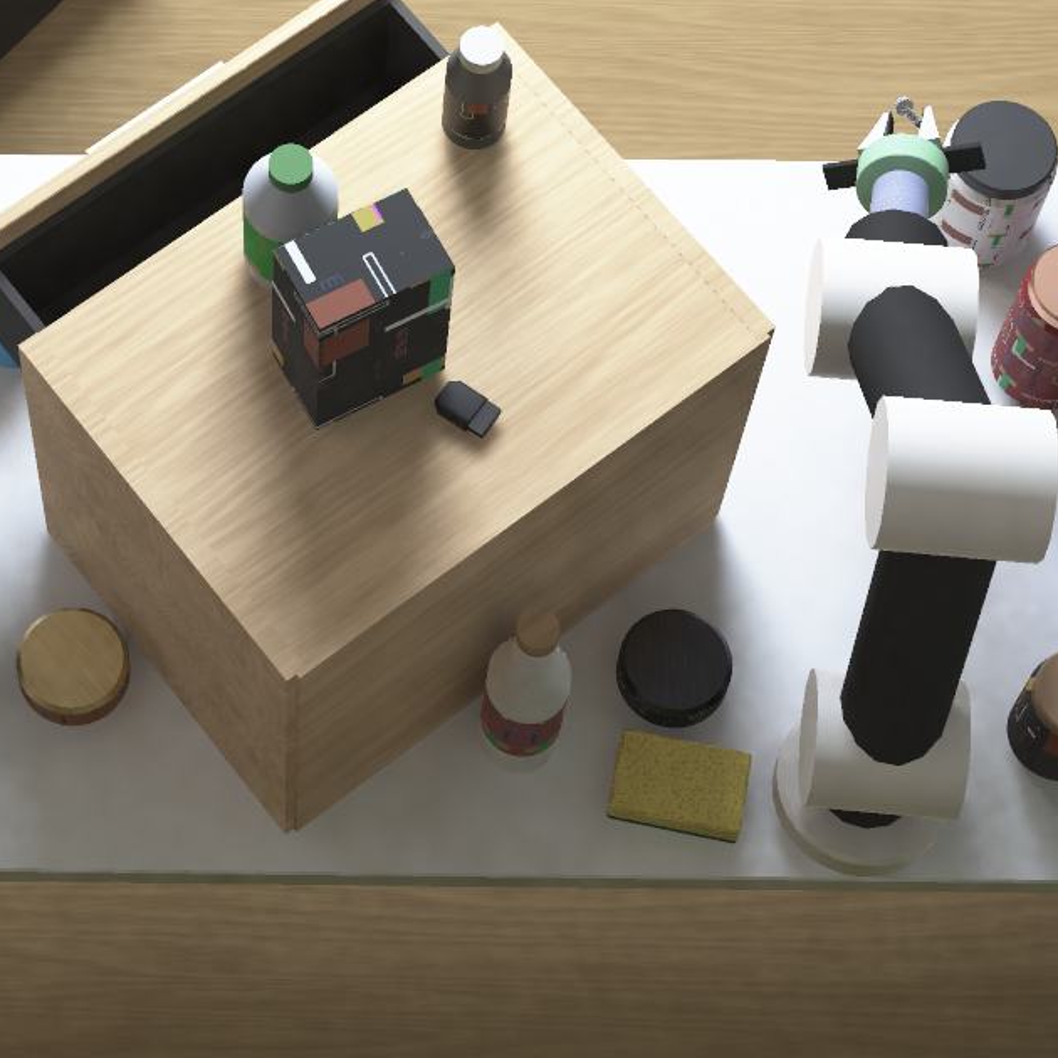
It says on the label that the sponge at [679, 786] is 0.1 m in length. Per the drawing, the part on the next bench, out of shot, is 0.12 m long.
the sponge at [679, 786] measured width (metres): 0.07
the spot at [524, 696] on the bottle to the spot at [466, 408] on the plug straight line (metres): 0.25
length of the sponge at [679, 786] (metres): 0.1
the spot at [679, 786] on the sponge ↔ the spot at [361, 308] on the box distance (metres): 0.58
